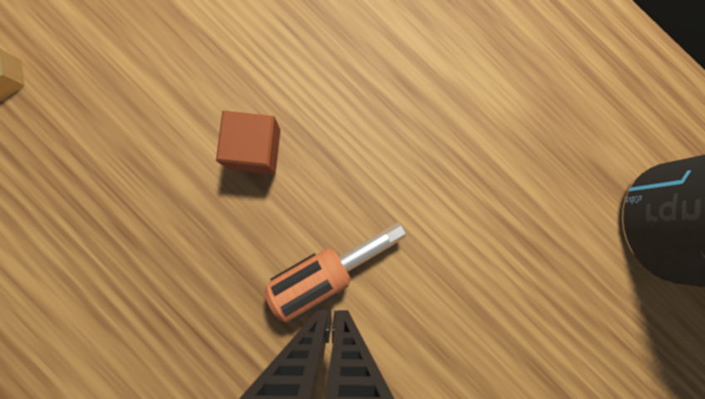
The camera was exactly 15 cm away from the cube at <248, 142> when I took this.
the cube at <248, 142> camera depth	15 cm.
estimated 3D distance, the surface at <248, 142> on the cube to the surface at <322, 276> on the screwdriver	6.5 cm.
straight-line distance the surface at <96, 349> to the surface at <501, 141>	21.9 cm.
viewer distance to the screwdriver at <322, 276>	14.9 cm.
